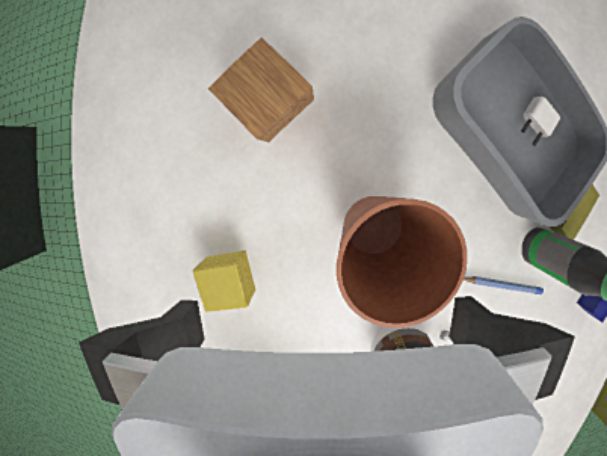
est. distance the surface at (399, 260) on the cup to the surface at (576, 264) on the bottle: 16.2 centimetres.
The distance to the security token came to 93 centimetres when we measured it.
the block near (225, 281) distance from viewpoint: 26.5 centimetres.
